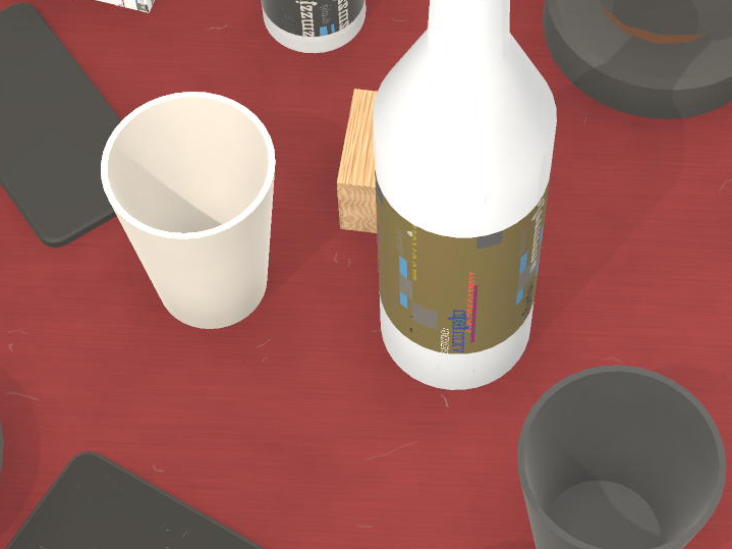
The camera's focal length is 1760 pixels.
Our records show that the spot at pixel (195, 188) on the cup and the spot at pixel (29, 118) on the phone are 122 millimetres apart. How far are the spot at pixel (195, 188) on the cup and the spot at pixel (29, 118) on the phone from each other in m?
Based on your figure, 0.122 metres.
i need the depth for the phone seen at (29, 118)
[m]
It's 0.948 metres away.
